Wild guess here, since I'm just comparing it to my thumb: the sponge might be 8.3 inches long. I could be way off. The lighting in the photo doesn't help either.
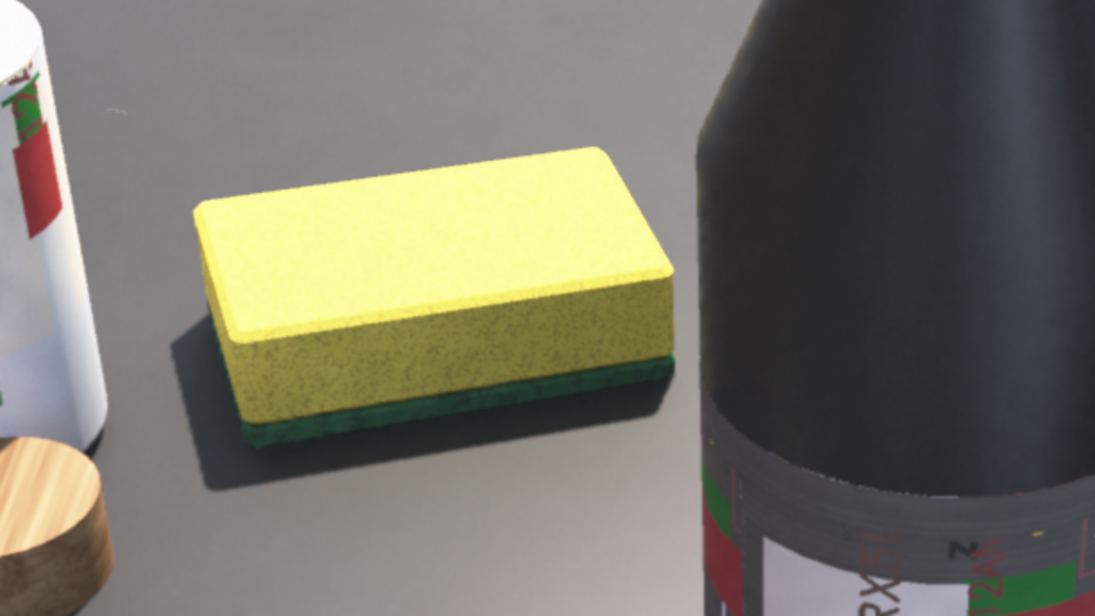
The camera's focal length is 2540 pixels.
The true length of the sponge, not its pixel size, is 4.5 inches.
